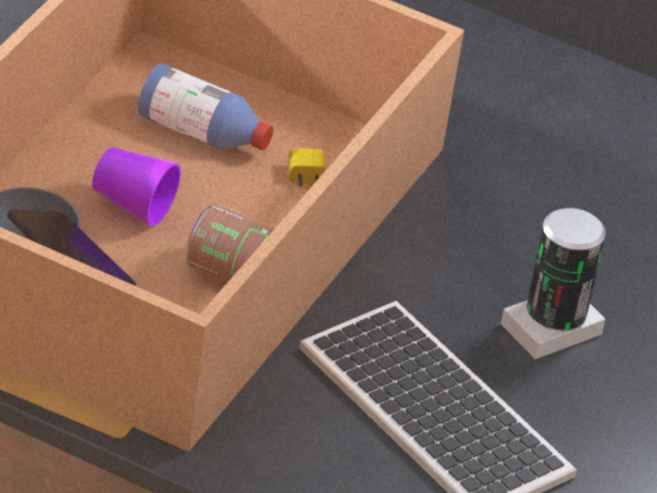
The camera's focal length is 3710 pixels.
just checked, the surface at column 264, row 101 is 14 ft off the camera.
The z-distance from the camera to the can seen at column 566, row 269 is 12.9 ft.
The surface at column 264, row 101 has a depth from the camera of 14 ft.
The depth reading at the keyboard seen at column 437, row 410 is 12.7 ft.
